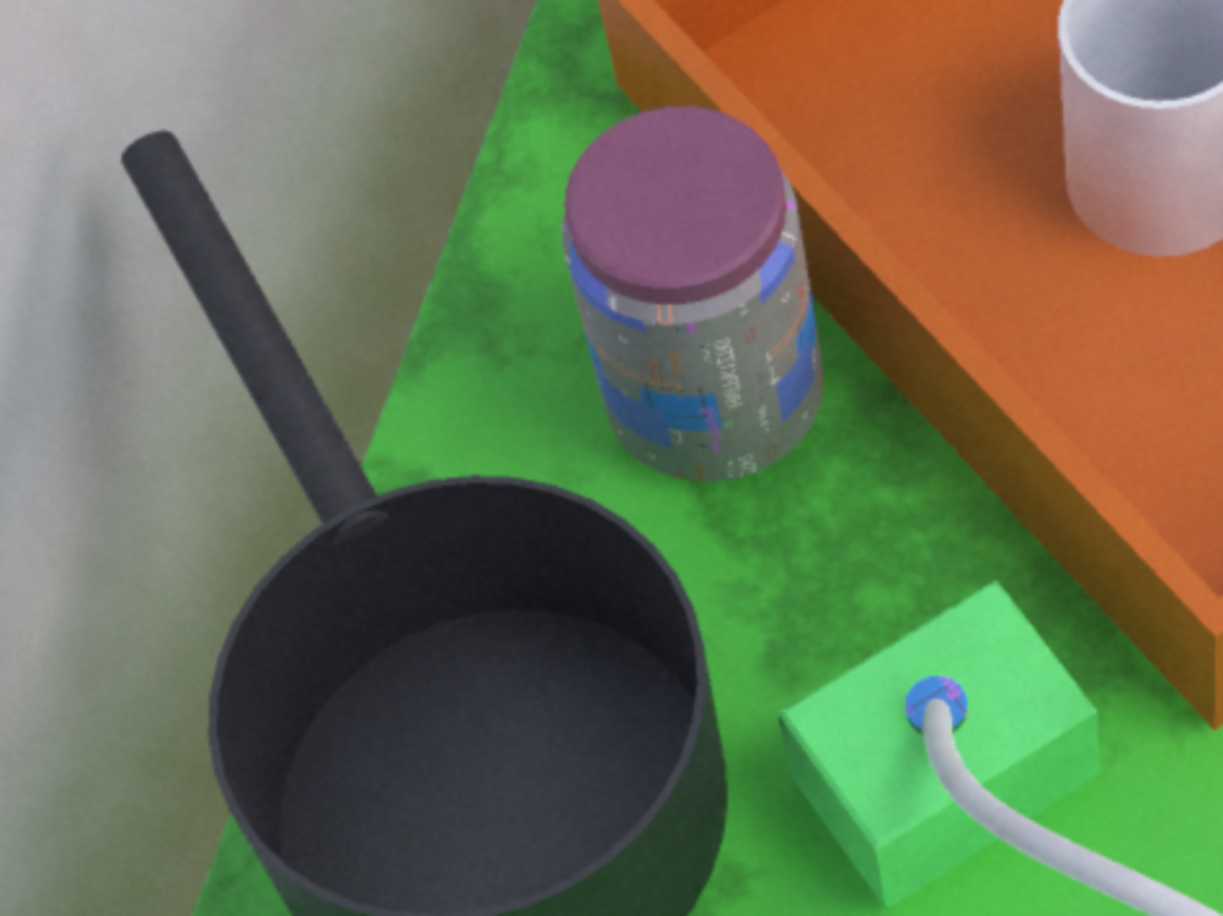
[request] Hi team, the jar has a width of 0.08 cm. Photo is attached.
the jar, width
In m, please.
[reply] It looks closer to 0.08 meters, so I'd double-check that 0.08 cm.
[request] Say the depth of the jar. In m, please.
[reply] 1.3 meters
